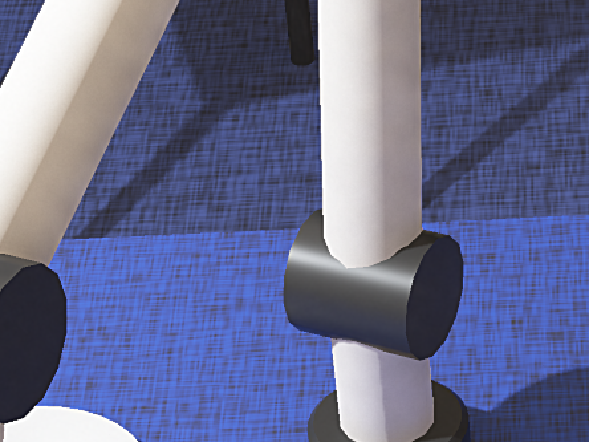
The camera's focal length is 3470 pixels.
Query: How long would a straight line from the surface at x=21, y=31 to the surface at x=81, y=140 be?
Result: 2.5 m
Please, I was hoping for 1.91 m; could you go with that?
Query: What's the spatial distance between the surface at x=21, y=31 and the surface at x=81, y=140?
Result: 2.5 m
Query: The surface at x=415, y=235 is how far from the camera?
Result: 2.04 m
